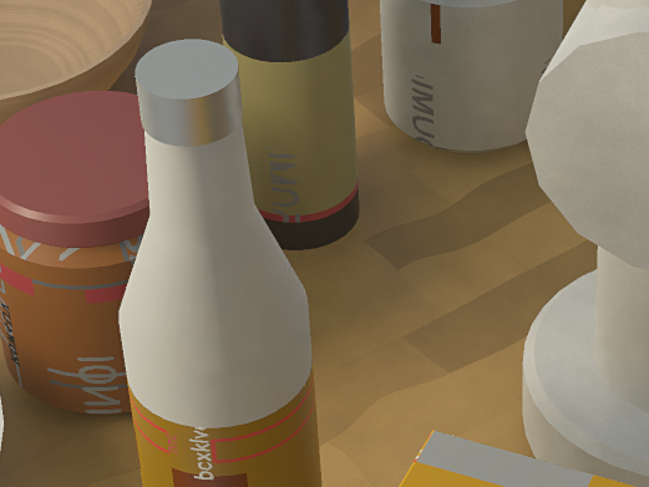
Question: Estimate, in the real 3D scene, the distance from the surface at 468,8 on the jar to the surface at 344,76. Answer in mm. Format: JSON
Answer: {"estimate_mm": 67}

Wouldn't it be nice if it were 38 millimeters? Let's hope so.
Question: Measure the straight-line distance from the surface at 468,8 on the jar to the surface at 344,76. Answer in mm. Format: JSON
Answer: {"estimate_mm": 67}

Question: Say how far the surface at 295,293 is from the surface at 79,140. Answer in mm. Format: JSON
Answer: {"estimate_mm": 177}

